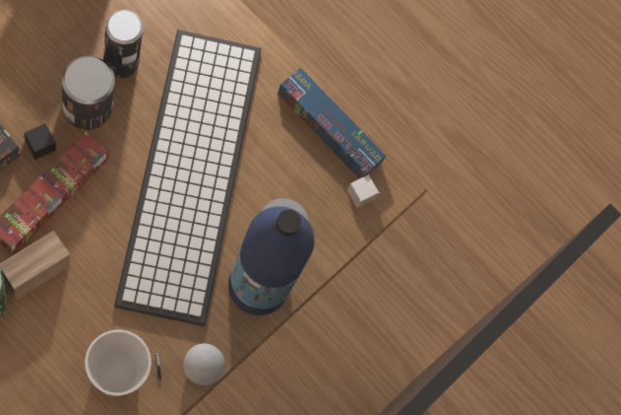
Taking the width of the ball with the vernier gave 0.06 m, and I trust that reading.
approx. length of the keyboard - 0.46 m
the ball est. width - 0.06 m
